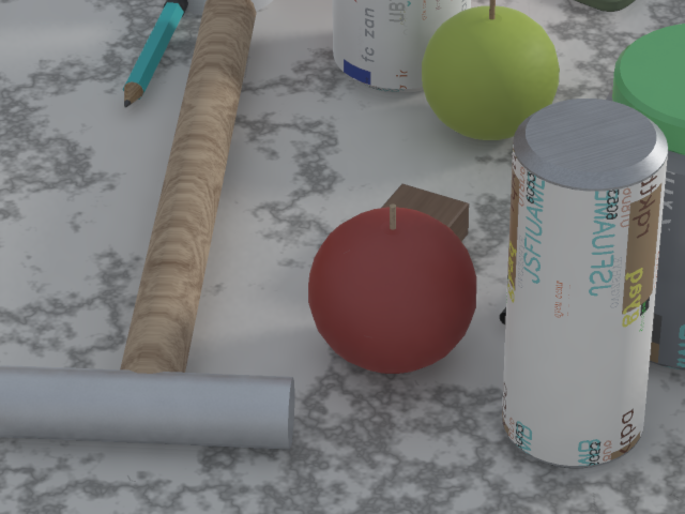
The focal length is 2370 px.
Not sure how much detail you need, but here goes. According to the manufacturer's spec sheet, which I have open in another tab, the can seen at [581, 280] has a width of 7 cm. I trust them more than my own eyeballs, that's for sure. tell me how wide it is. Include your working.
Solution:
True size = 7.0 cm (given)
Answer: 7.0 cm
